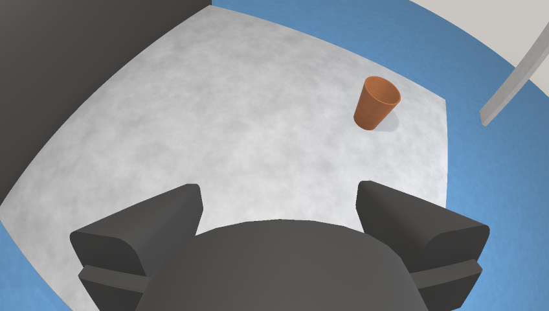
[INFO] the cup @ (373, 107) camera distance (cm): 49.1
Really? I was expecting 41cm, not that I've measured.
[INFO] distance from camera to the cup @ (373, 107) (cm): 49.1
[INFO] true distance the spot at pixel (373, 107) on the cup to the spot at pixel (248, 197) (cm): 29.9
